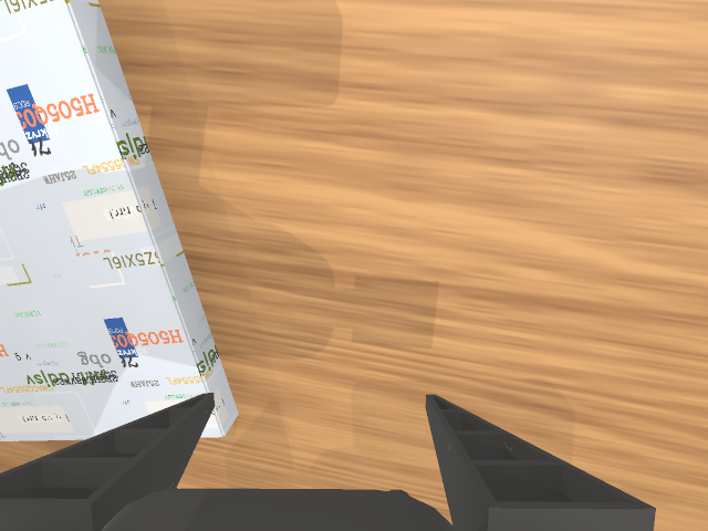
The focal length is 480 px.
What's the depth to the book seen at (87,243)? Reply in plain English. The distance between the lens and the book seen at (87,243) is 20.7 cm.
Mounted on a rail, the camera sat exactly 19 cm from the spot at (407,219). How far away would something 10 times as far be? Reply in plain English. Going by the figure you gave, it's 190 cm.
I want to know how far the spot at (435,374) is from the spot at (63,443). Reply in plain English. Measured point to point, the spot at (435,374) and the spot at (63,443) are 22.5 cm apart.
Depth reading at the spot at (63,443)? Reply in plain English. In camera coordinates, the spot at (63,443) has a depth of 28.3 cm.
